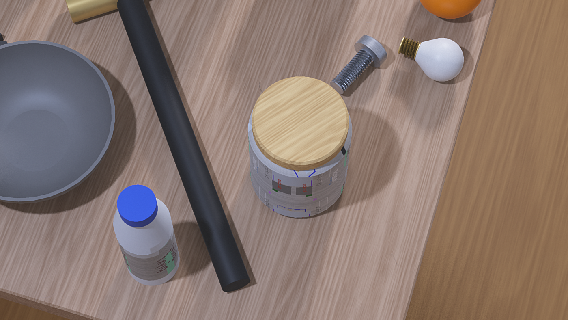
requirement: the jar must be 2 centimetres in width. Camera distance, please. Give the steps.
Physical size ≈ 8.1 cm
Endpoints: (249, 148), (350, 145)
Size in the image = sqrt((350 - 249)^2 + (148 - 145)^2) = 101 px
Focal length ≈ 1290 px
Distance from the camera = focal length * physical size / size in the image = 1290 * 8.1 / 101 = 103.5 cm
